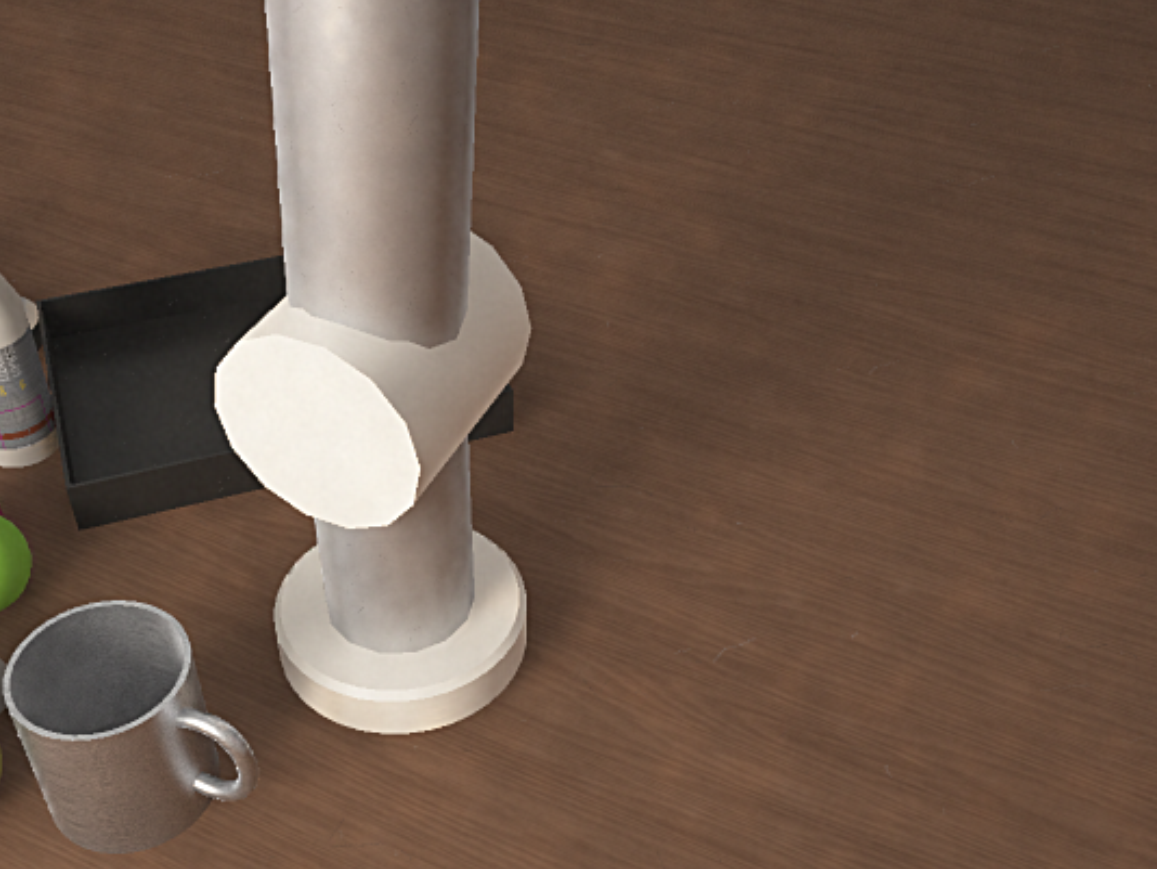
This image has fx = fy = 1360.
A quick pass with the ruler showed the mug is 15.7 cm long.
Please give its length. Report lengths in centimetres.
15.7 cm
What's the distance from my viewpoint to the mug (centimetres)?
80.5 cm
